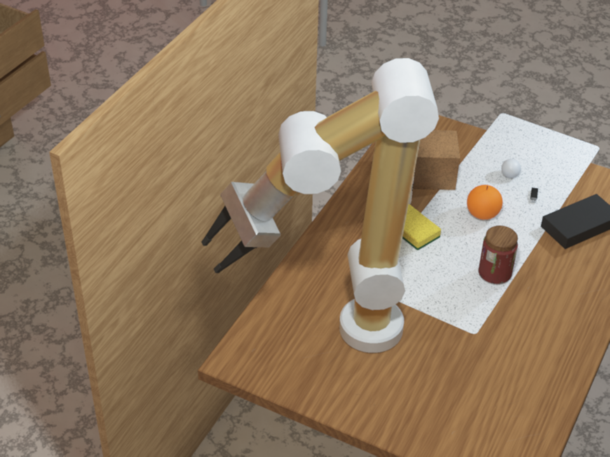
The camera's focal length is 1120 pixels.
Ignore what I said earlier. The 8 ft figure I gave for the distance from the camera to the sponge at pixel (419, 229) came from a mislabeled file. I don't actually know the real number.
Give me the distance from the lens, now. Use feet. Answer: About 7.5 ft from the camera.
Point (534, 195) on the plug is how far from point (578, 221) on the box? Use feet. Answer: Approximately 0.4 ft.
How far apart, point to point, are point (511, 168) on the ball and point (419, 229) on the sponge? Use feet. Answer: It comes to 0.9 ft.
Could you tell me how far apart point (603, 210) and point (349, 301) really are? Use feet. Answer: Just about 1.9 ft.
